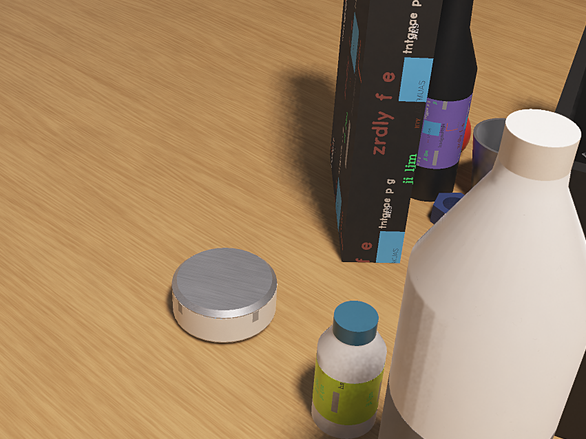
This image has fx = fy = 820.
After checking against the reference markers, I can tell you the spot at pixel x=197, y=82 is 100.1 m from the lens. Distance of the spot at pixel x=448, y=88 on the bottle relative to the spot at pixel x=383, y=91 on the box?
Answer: Close to 13.4 cm.
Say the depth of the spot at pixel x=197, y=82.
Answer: Roughly 100.1 cm. The 100.1 m figure must have the wrong number or unit.
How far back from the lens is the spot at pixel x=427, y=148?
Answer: Roughly 78.6 cm from the viewpoint.
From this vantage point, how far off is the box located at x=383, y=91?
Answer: It's 63.4 cm away.
